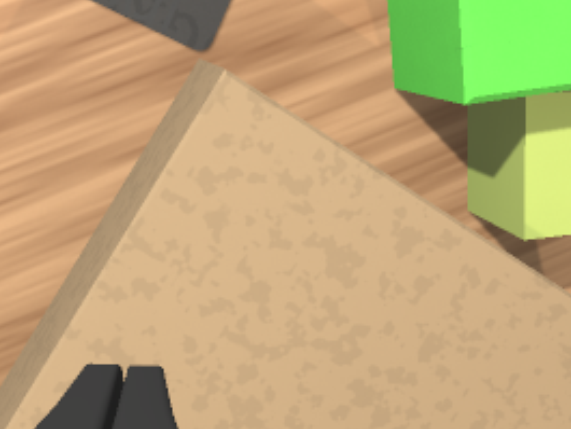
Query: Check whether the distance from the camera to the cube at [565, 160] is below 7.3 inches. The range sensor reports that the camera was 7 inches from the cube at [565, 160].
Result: Yes.
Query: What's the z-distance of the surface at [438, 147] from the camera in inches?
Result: 8
